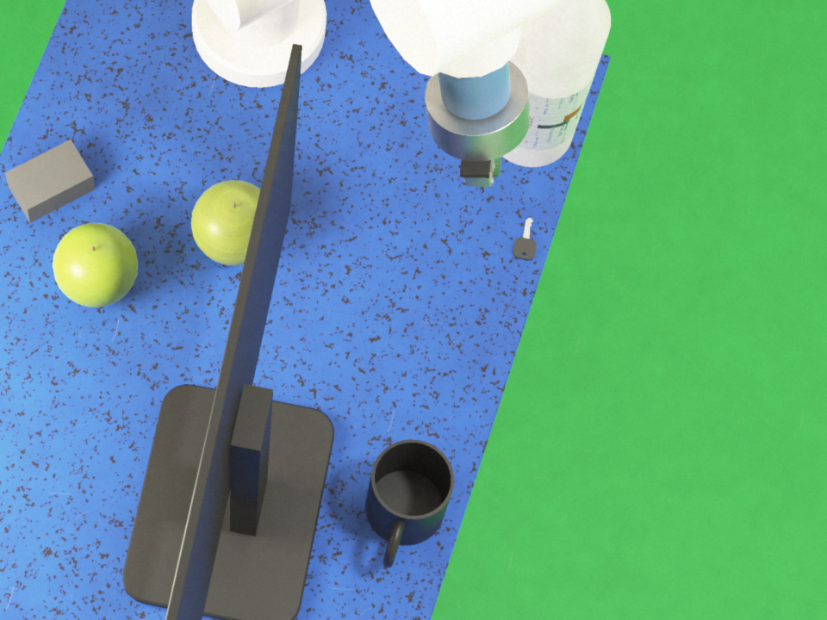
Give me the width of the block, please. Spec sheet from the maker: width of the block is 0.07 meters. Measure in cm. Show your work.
True size = 7.0 cm (your figure)
No estimate is needed, so the answer is 7.0 cm.
